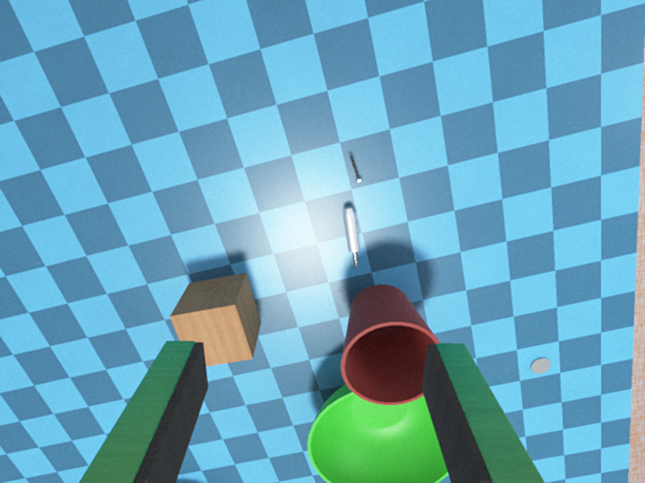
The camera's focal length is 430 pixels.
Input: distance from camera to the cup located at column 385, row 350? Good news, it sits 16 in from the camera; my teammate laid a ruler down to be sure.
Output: 16 in
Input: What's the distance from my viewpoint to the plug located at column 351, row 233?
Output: approx. 14.6 in
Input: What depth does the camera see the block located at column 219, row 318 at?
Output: approx. 13.9 in
